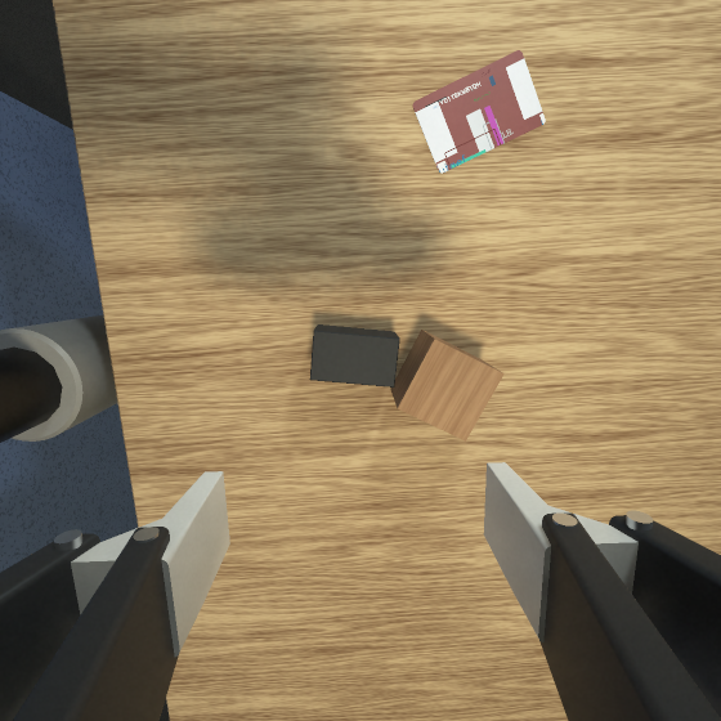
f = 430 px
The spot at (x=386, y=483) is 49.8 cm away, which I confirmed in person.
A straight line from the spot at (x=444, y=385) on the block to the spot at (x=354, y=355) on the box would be 9 cm long.
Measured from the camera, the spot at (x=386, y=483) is 49.8 cm away.
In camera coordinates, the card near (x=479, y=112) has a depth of 42.3 cm.
